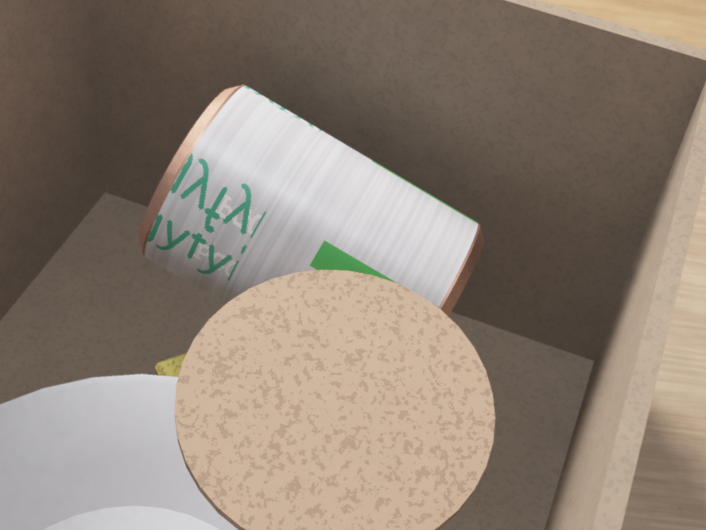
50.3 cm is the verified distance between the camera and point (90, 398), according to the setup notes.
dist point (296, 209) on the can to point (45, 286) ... 22 cm
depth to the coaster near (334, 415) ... 45.3 cm
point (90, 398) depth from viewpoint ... 50.3 cm
